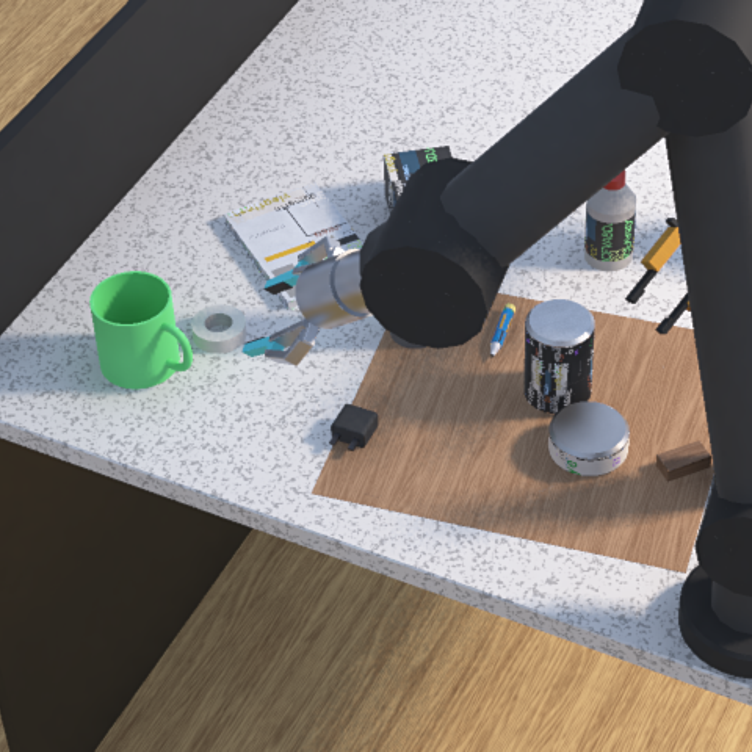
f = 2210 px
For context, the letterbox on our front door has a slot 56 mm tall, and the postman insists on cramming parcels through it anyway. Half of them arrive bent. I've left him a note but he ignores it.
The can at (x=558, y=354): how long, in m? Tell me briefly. It measures roughly 0.12 meters.
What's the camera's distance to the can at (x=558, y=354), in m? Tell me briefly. It's about 2.33 meters away.
